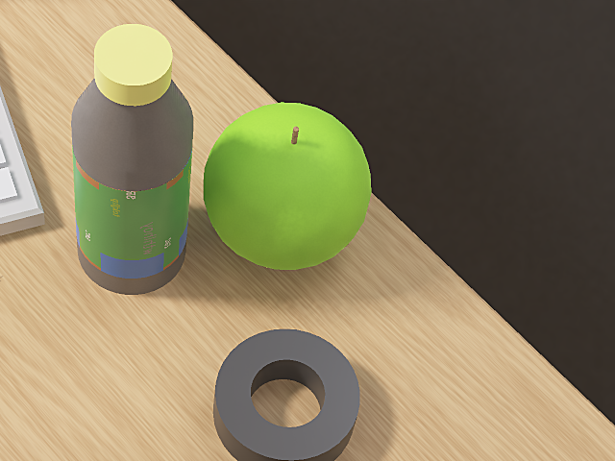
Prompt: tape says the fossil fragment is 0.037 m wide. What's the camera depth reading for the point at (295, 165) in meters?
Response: 0.691 m

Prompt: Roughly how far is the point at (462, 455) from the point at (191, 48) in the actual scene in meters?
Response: 0.249 m

